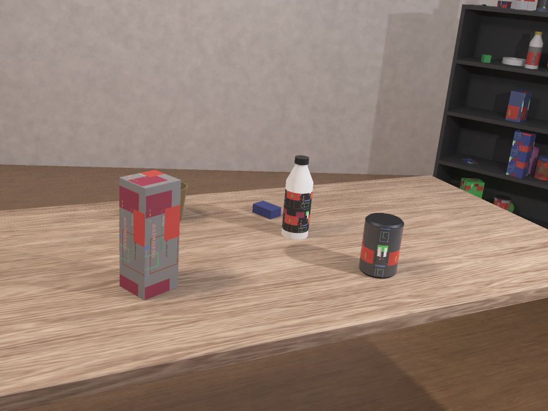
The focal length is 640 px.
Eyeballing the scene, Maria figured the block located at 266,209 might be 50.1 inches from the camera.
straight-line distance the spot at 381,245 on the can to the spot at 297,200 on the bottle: 8.9 inches
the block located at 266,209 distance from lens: 58.2 inches
